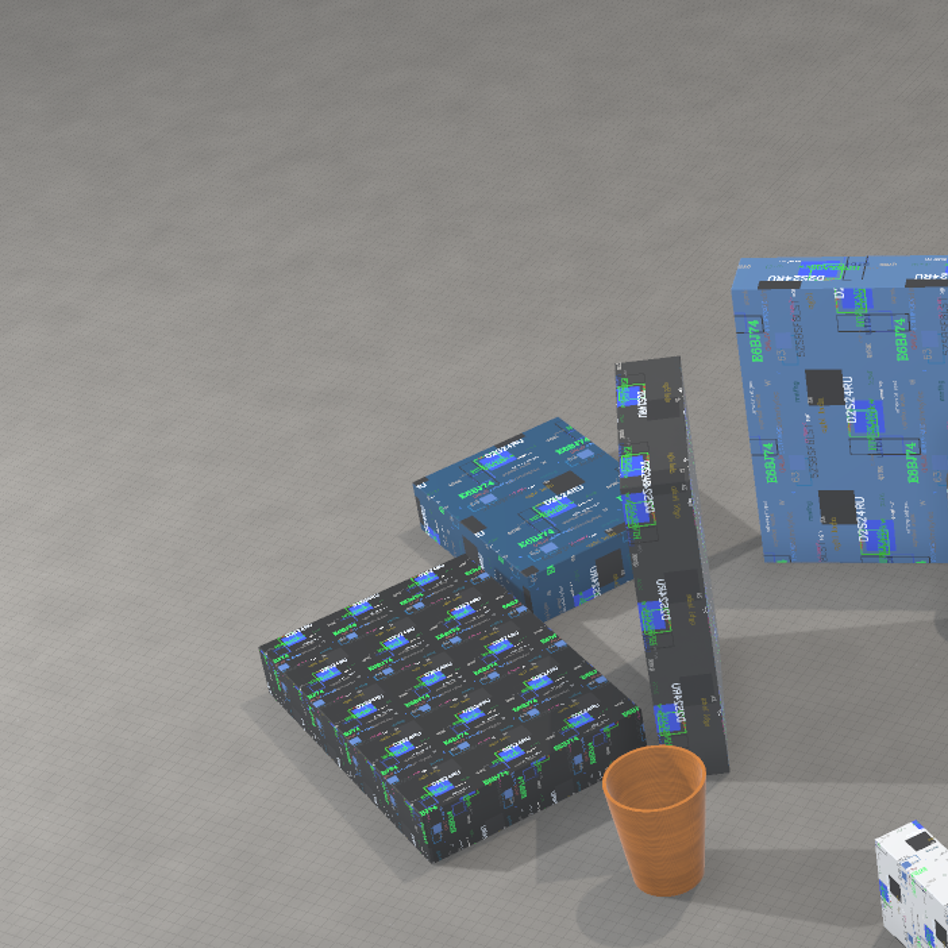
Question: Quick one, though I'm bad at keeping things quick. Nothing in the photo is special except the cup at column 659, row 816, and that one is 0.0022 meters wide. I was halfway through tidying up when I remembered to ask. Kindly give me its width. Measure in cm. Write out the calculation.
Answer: 0.0022 meters can't be right, so I'll go by the picture.
Depth ~ 237.7 cm
Edge pixels: (615, 821), (704, 821)
Span in the image = 704 - 615 = 89 px
Focal length ~ 3050 px
Actual span = depth * span in the image / focal length = 237.7 * 89 / 3050 = 6.9 cm
